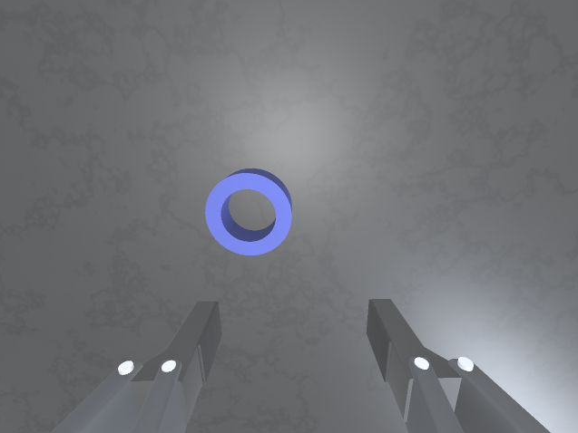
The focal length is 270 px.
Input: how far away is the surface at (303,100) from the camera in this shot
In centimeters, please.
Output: 15.6 centimeters or so.
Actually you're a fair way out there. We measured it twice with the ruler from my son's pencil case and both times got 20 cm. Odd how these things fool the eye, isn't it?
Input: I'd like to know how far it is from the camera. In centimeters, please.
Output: That's given as 20 centimeters.
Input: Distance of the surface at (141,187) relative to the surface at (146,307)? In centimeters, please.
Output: It comes to 11.7 centimeters.
